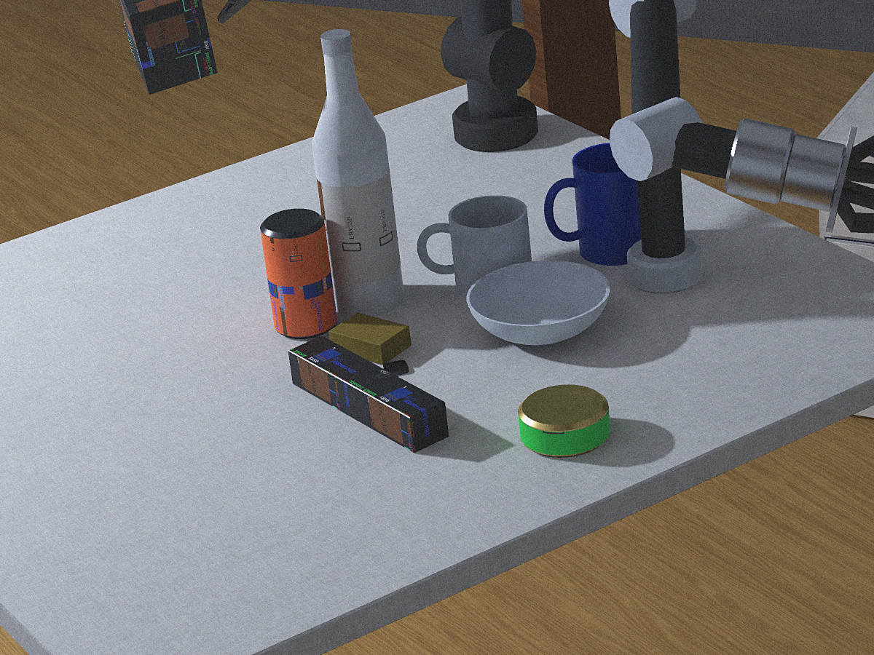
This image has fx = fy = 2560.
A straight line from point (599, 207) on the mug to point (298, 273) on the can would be 0.3 metres long.
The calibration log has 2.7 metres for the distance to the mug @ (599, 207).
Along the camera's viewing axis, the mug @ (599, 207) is 2.7 metres out.
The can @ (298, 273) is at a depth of 2.6 metres.
